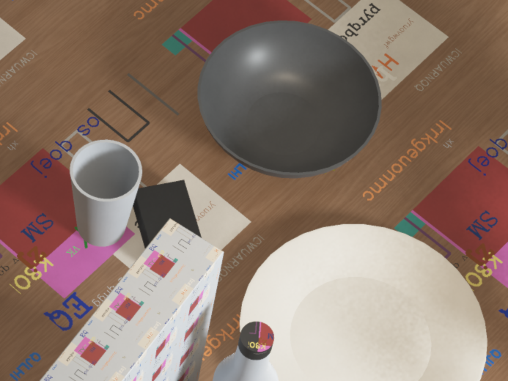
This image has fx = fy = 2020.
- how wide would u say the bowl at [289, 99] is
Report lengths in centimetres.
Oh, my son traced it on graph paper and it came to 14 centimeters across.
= 14
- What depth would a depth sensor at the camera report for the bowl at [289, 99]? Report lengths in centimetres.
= 159
